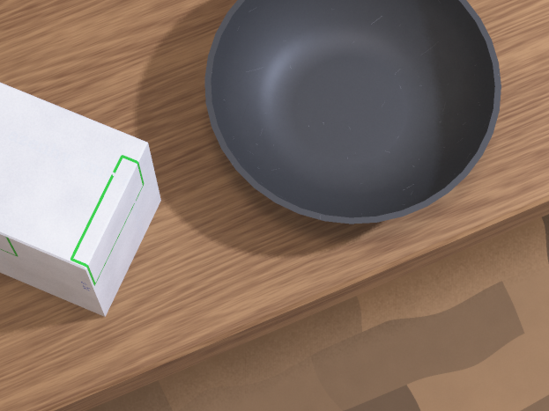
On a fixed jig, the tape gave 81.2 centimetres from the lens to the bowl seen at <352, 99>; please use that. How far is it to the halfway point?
40.6 centimetres
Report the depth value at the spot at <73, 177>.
71.8 centimetres
